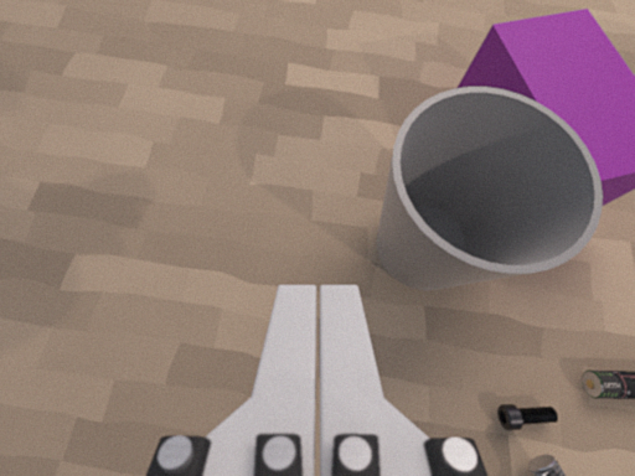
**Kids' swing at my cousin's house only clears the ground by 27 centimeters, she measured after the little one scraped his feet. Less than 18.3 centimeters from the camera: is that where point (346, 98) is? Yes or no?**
no

